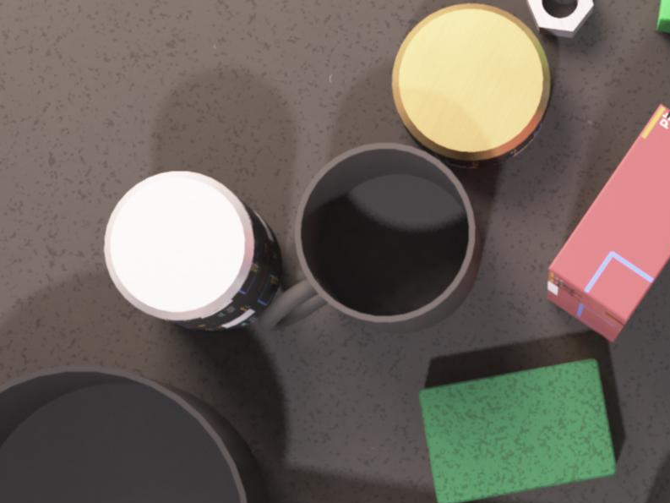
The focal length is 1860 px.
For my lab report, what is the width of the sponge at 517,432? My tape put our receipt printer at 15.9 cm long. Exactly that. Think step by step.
Depth ≈ 99.0 cm
Endpoints: (507, 373), (528, 490)
Apparent size = √((528 - 507)² + (490 - 373)²) = 119 px
True size = depth × apparent size / focal length = 99.0 × 119 / 1860 = 6.3 cm
